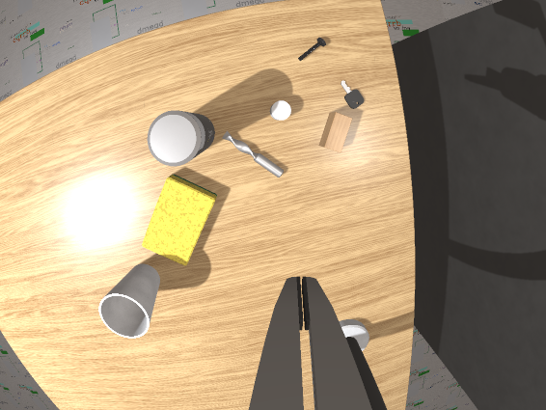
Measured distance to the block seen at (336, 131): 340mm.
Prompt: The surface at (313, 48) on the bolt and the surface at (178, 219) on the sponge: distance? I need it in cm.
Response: I get 26.5cm.

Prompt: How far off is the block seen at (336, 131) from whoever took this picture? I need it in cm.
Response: Depth: 34cm.

